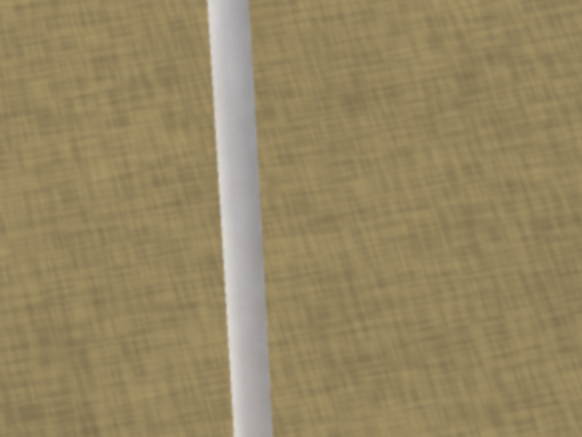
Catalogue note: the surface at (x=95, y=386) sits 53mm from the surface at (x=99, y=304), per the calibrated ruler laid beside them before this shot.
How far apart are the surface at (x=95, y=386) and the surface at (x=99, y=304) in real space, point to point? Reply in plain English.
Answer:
I get 53mm.
